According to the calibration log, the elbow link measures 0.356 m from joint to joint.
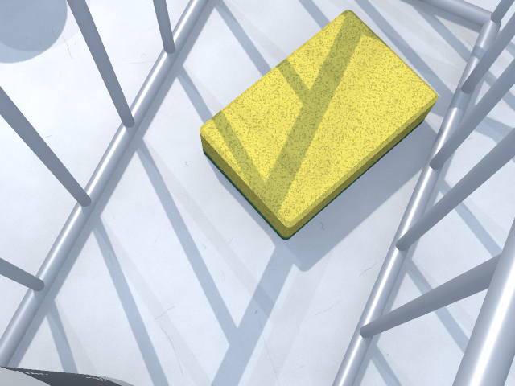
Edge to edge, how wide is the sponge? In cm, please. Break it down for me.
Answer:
Depth ≈ 34.6 cm
Opposite edges: (272, 69), (363, 173)
Size in the image = sqrt((363 - 272)^2 + (173 - 69)^2) = 138 px
Focal length ≈ 690 px
True size = depth * size in the image / focal length = 34.6 * 138 / 690 = 6.9 cm
